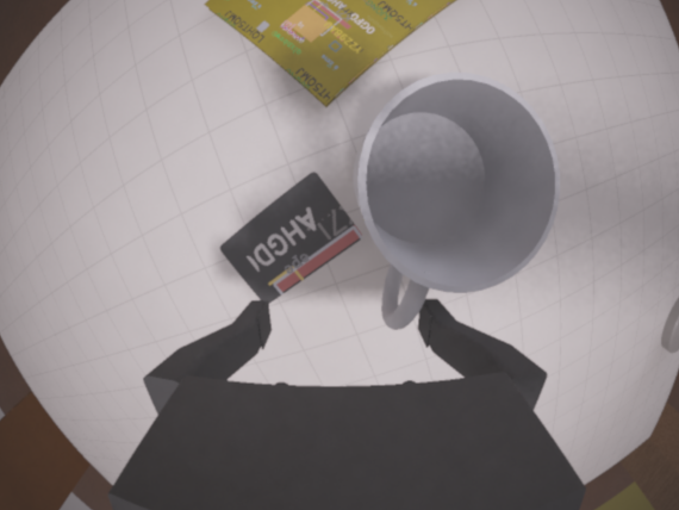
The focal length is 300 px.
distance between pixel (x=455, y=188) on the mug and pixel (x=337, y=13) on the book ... 13.8 centimetres.
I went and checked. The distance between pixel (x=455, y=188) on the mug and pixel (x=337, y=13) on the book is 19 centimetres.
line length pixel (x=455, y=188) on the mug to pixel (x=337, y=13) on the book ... 19 centimetres.
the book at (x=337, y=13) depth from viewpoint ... 20.1 centimetres.
